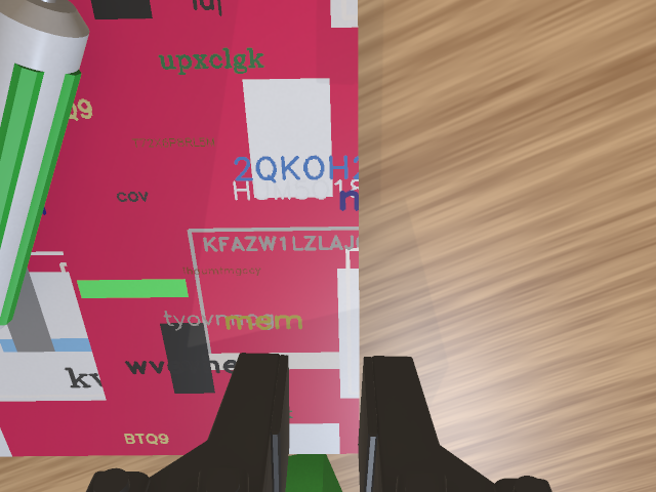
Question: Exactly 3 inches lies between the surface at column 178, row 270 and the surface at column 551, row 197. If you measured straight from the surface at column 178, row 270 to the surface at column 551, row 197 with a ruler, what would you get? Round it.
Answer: 3 inches

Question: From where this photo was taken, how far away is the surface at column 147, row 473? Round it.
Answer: approx. 6 inches

